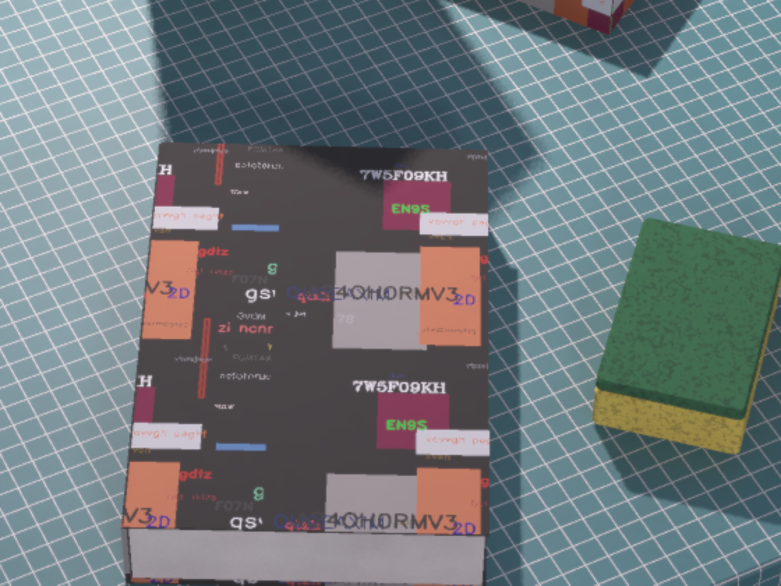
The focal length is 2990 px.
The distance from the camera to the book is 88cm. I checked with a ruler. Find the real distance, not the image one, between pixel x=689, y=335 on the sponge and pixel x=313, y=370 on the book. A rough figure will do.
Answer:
11cm
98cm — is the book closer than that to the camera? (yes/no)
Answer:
yes
